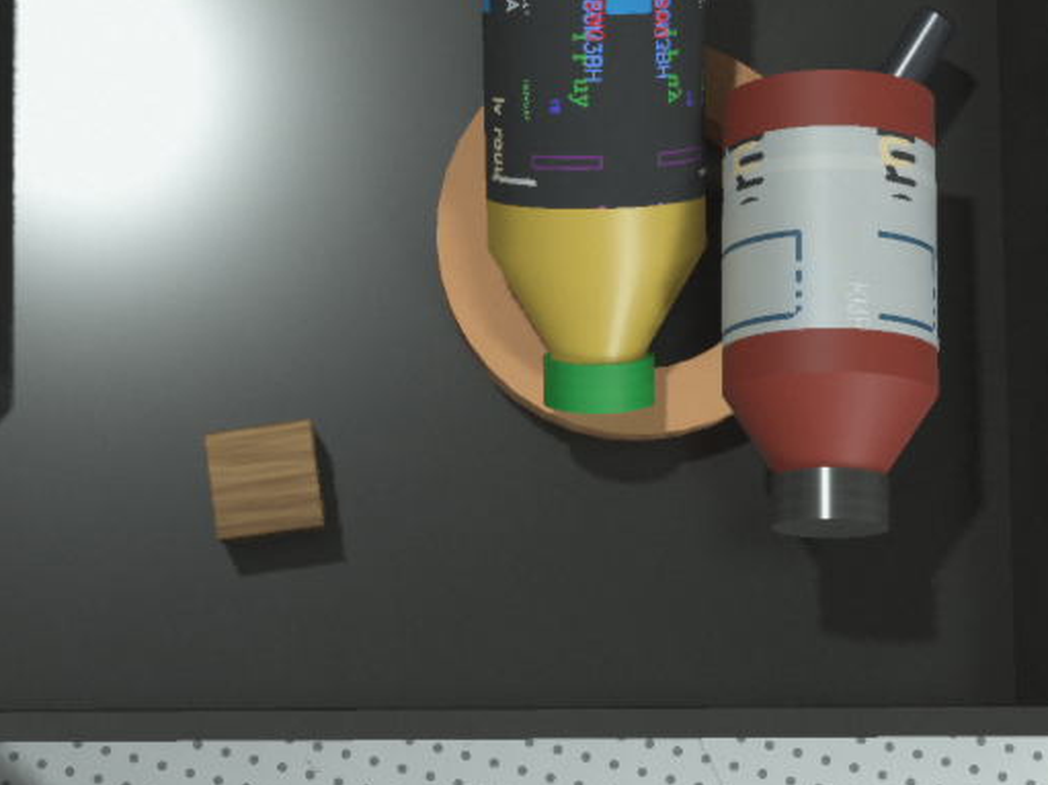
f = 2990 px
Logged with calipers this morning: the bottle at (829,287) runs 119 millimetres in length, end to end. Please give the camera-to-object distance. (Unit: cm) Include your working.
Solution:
Physical size = 11.9 cm (as stated)
Edges: (829, 70), (829, 535)
Size in pixels = 535 - 70 = 465 px
Depth = focal length · physical size / size in pixels = 2990 · 11.9 / 465 = 76.5 cm
